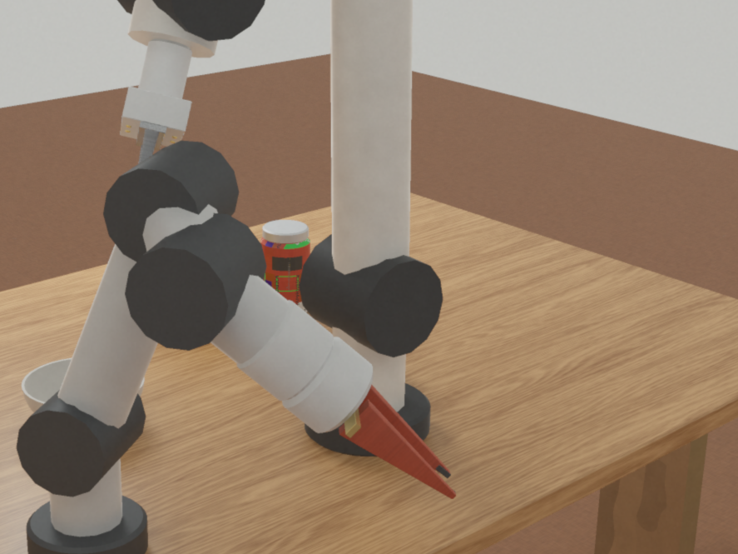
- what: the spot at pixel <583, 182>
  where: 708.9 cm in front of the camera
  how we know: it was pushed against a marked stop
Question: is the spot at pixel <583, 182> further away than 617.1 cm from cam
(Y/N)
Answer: Y

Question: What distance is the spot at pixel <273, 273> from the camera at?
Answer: around 233.8 cm

